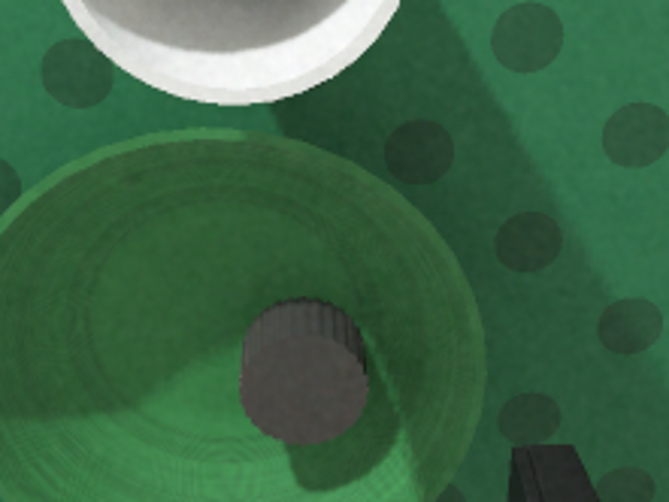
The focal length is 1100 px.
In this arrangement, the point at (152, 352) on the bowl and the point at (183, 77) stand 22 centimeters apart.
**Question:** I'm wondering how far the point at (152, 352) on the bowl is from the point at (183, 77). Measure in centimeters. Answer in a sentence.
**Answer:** The direct distance between the point at (152, 352) on the bowl and the point at (183, 77) works out to 22 centimeters.

